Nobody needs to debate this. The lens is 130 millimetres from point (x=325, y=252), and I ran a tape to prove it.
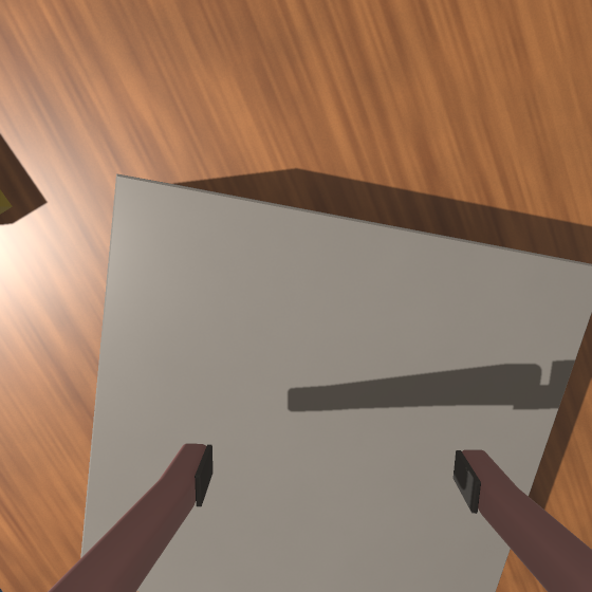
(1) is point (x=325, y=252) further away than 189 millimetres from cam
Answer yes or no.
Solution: No
